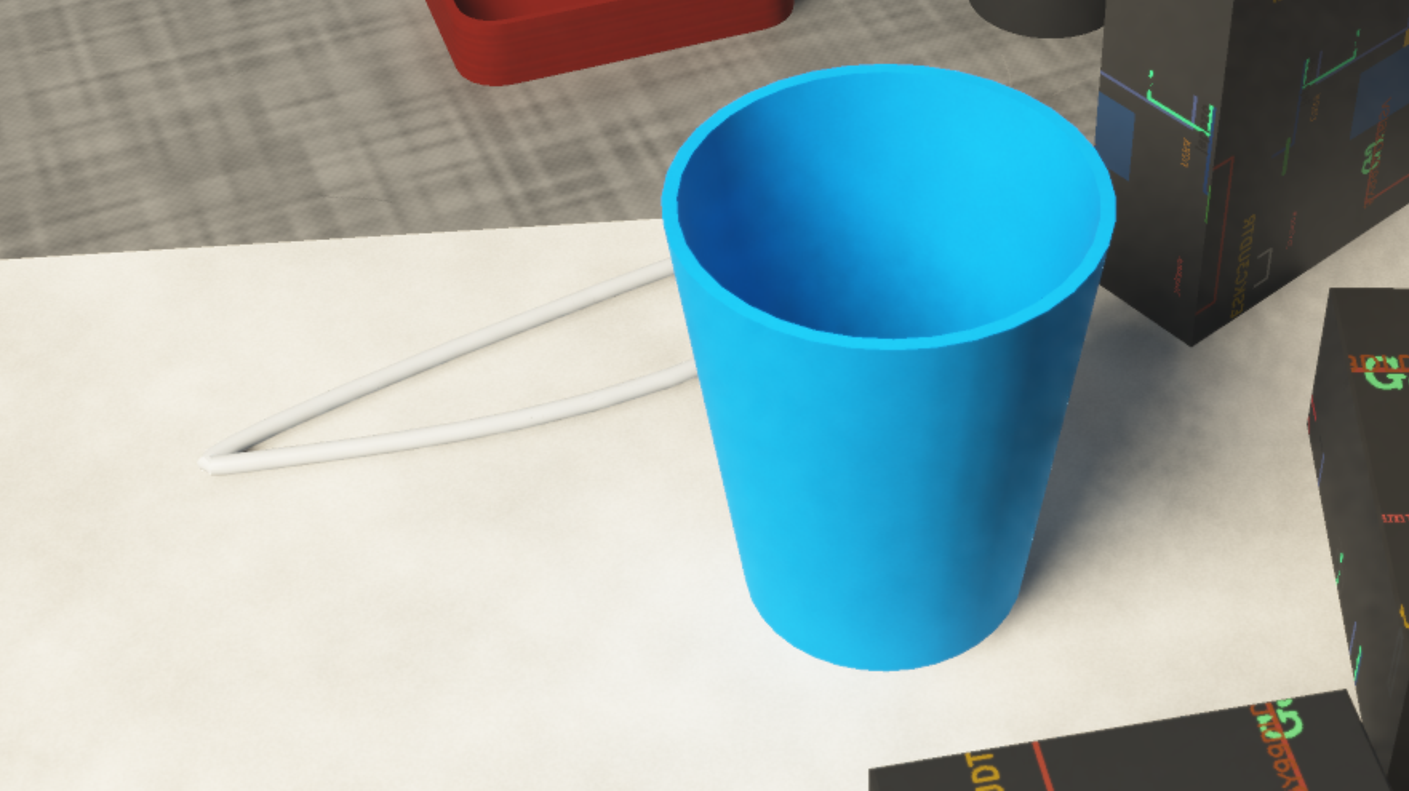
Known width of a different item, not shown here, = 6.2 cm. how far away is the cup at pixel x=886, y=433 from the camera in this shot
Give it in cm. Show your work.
Real size ≈ 7.9 cm
Opposite edges: (683, 313), (1066, 411)
Size in the image = √((1066 − 683)² + (411 − 313)²) = 395 px
Focal length ≈ 2430 px
Depth = focal length × real size ÷ size in the image = 2430 × 7.9 ÷ 395 = 48.6 cm
